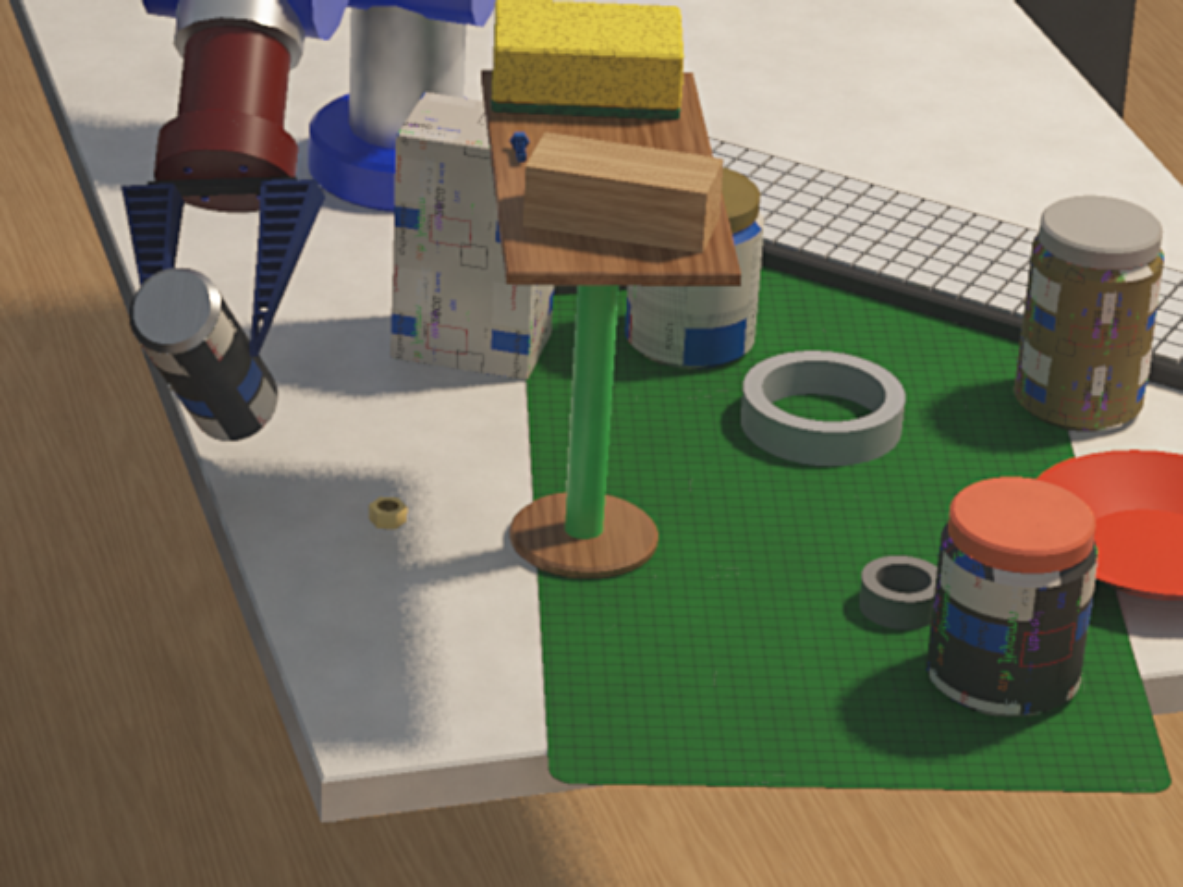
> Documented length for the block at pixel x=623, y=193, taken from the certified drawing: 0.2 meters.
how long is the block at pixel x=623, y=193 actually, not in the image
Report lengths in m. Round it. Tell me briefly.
Along its longest axis, the block at pixel x=623, y=193 measures 0.2 meters.
